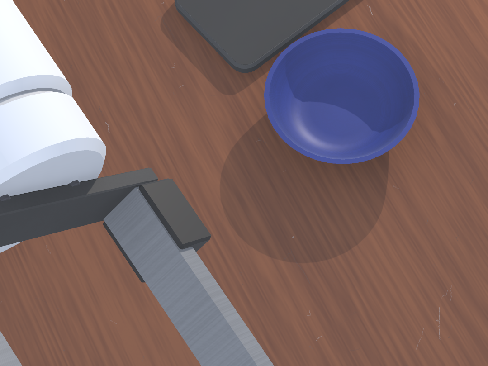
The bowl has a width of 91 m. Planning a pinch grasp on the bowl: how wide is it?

It looks closer to 91 mm, so I'd double-check that 91 m.

